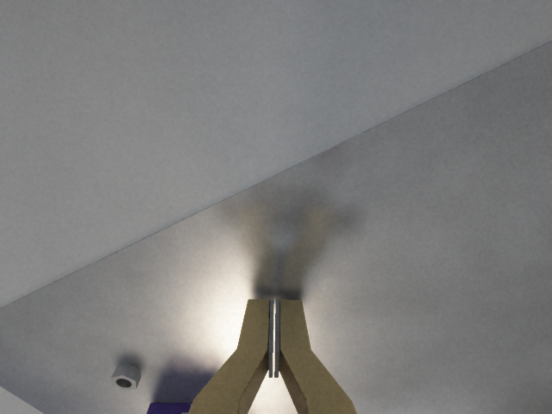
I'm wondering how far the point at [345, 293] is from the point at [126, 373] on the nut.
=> 123 millimeters
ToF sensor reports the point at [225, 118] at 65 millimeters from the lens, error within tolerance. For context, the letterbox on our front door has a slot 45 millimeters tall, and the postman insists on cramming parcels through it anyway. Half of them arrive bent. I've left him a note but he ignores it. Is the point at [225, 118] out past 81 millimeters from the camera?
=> Nope
